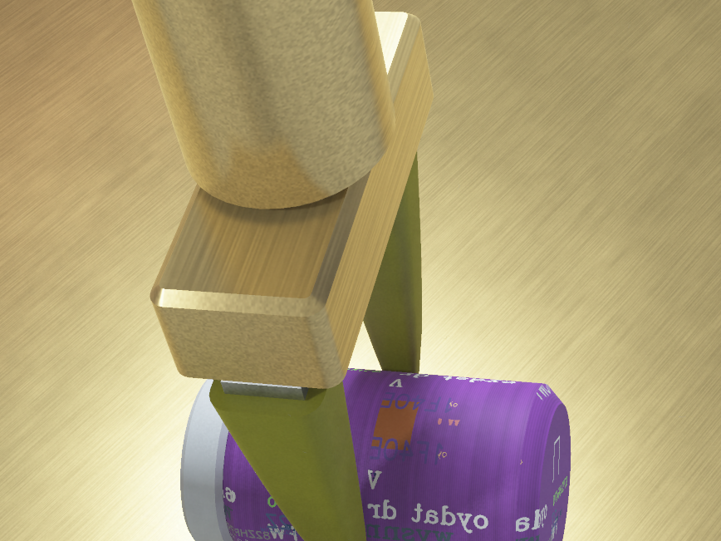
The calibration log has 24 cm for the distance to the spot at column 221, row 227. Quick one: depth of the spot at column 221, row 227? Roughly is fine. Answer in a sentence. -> Seen from the camera, the spot at column 221, row 227 lies at a depth of 24 cm.
